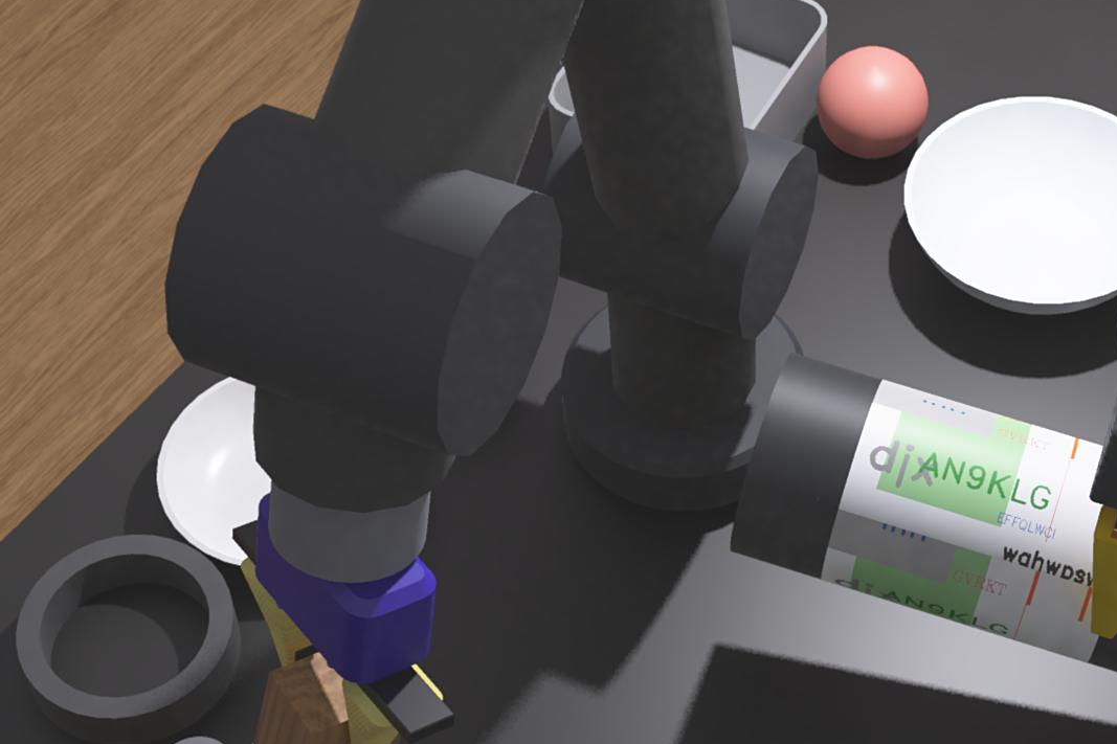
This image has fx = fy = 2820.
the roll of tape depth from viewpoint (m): 1.29
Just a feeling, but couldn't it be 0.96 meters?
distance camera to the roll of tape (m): 1.29
